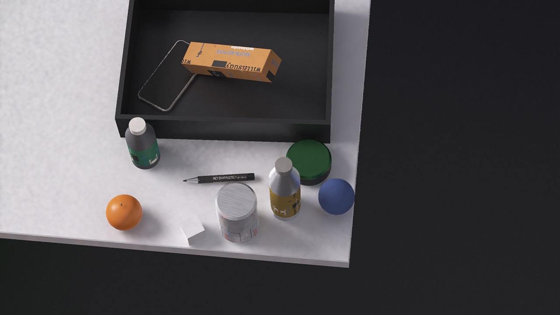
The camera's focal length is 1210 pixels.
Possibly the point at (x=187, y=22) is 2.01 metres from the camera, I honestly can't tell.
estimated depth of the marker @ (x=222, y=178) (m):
2.26
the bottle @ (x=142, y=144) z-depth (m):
2.2
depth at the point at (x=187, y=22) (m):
2.43
